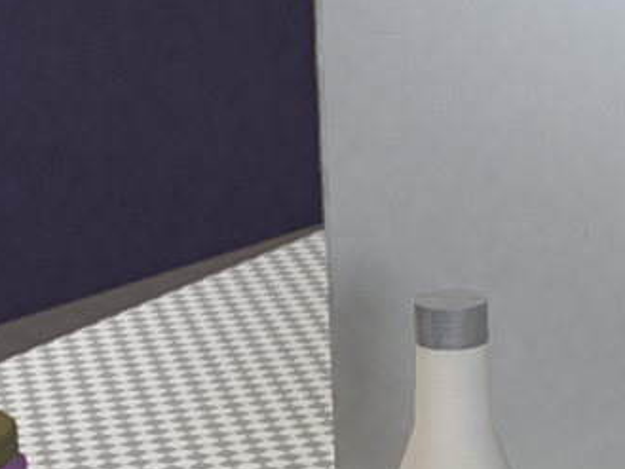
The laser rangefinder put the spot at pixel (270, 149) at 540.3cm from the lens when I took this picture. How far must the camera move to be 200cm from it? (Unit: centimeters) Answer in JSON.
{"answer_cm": 340.3}

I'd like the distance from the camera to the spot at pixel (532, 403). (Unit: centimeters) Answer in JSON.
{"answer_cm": 118.4}

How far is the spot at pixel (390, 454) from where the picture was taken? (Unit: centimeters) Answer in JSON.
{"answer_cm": 119.9}

